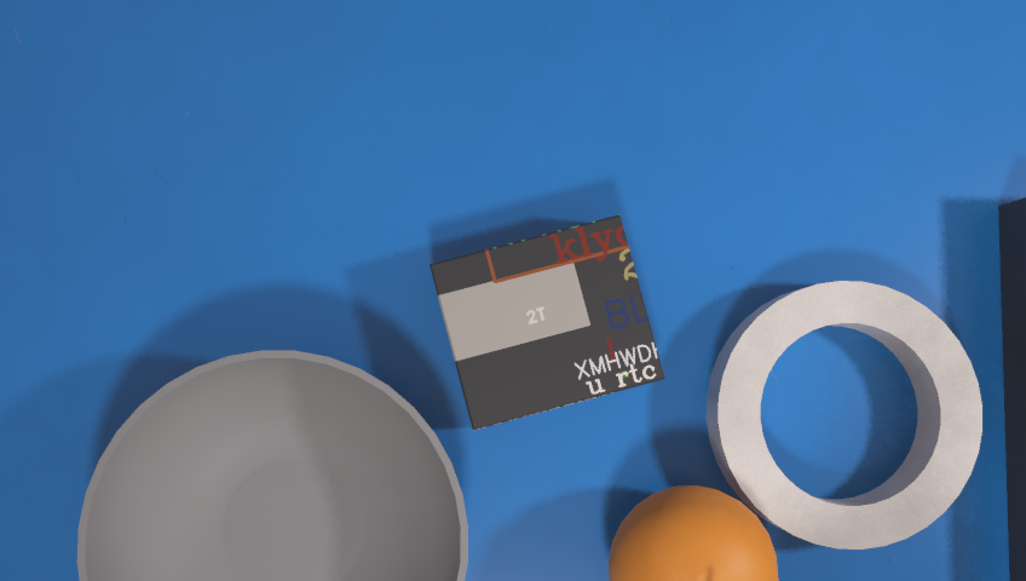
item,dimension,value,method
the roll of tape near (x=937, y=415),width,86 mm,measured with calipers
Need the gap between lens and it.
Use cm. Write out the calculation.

True size ≈ 8.6 cm (given)
Edges: (707, 415), (981, 415)
Size in pixels = 981 - 707 = 274 px
Focal length ≈ 1070 px
Depth = focal length · true size / size in pixels = 1070 · 8.6 / 274 = 33.6 cm
